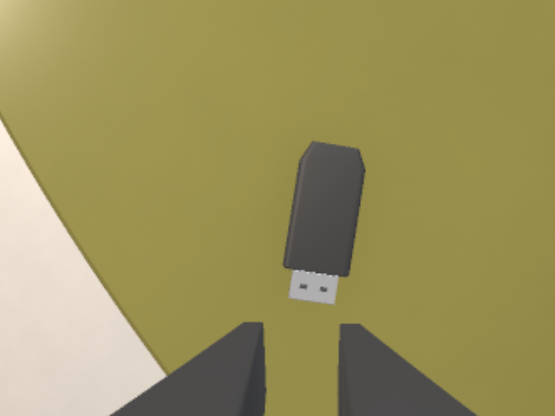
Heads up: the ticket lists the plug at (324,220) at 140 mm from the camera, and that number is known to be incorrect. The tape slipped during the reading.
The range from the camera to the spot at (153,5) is 185 mm.
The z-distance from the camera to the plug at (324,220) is 177 mm.
